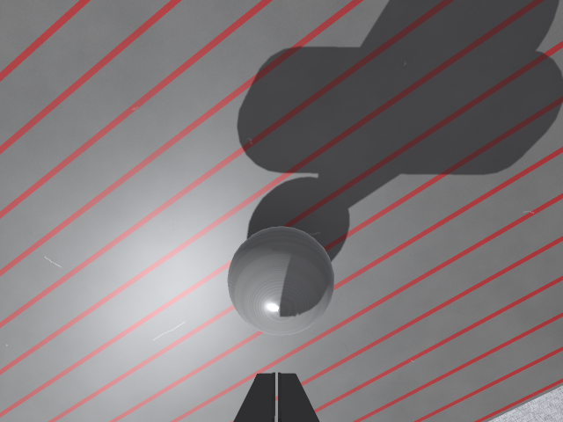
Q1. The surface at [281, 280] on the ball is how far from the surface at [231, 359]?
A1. I get 110mm.

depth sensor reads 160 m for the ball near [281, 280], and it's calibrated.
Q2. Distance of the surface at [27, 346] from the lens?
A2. Close to 238mm.

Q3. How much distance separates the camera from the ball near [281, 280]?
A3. 160 m can't be right. It looks like about 163mm.

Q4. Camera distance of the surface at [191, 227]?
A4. The camera is 212mm from the surface at [191, 227].

